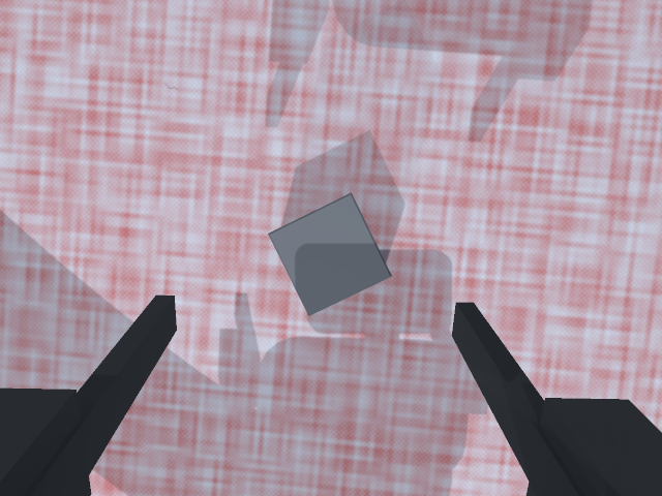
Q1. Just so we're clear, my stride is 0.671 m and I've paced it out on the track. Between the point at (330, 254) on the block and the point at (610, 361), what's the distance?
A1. 0.145 m.

